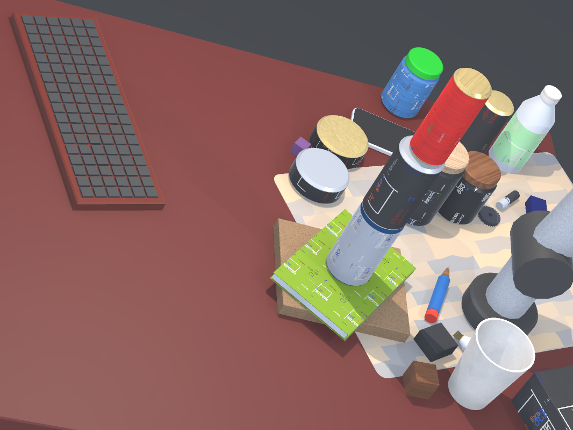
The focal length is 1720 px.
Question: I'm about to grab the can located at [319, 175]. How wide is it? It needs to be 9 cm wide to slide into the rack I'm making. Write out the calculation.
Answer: Distance ≈ 248.3 cm
Edge pixels: (294, 160), (344, 190)
Apparent size = √((344 − 294)² + (190 − 160)²) = 58 px
Real size = distance × apparent size ÷ focal length = 248.3 × 58 ÷ 1720 = 8.4 cm
